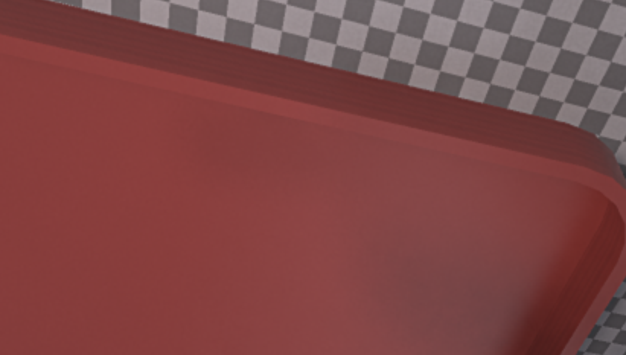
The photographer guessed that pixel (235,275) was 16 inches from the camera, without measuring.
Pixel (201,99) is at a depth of 8.8 inches.
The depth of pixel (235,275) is 10.4 inches.
